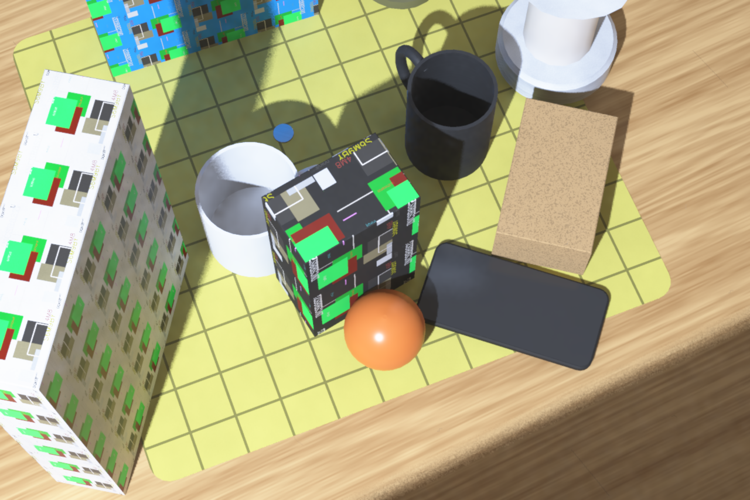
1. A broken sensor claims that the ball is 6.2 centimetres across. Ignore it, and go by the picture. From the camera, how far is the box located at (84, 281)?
89.4 centimetres
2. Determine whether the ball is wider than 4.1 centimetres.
Yes
